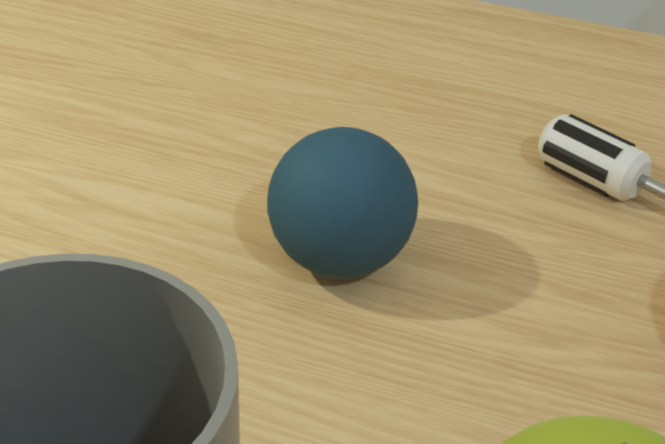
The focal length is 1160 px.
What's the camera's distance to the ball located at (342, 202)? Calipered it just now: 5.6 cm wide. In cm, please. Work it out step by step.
Real span = 5.6 cm (given)
Opposite edges: (267, 202), (418, 202)
Span in pixels = 418 − 267 = 151 px
Depth = focal length × real span / span in pixels = 1160 × 5.6 / 151 = 43.0 cm
